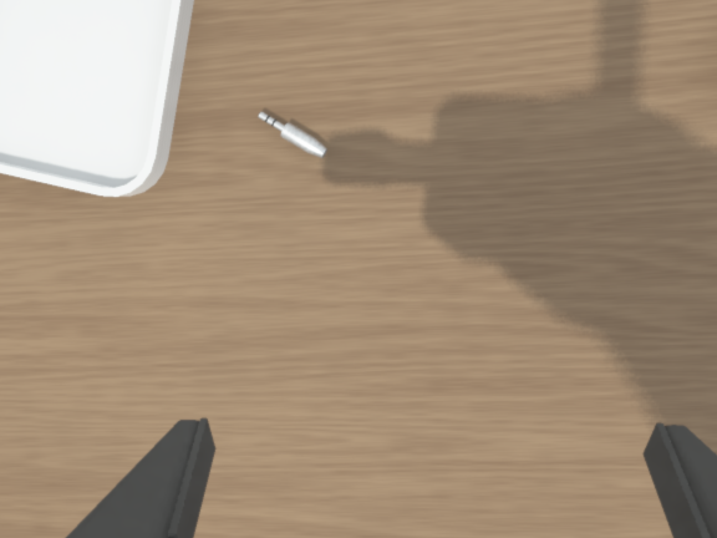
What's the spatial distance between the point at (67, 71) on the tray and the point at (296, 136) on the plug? Roughly 11.6 centimetres.
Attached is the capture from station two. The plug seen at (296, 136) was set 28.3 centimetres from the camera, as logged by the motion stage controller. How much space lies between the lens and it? 28.3 centimetres from the camera.
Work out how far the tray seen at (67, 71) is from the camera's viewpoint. 30 centimetres.
